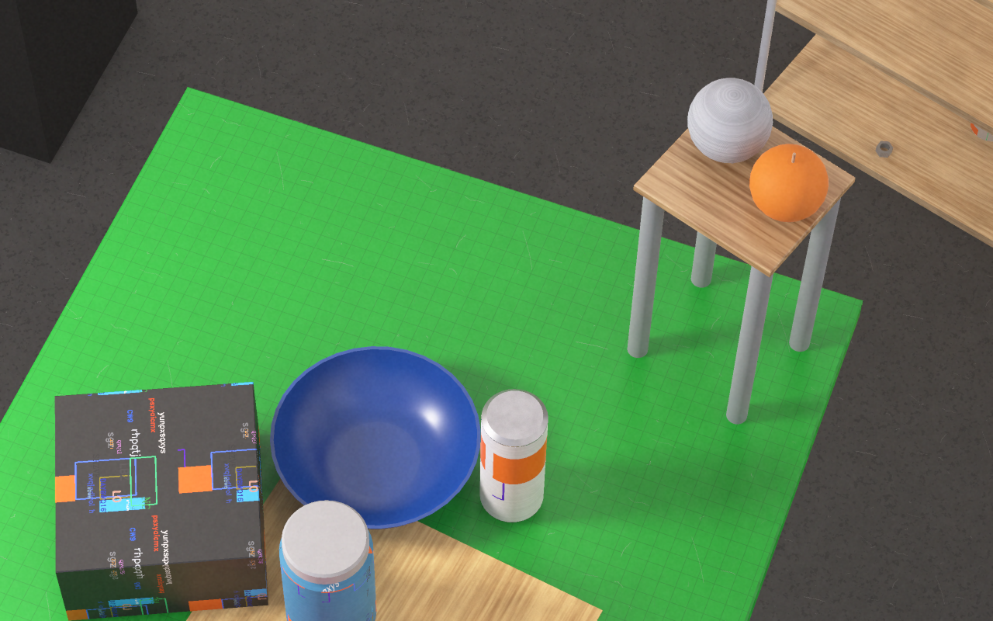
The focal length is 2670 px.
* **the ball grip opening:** 6 centimeters
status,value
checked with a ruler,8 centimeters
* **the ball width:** 8 centimeters
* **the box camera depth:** 262 centimeters
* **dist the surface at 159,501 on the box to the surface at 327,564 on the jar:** 21 centimeters
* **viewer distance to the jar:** 252 centimeters
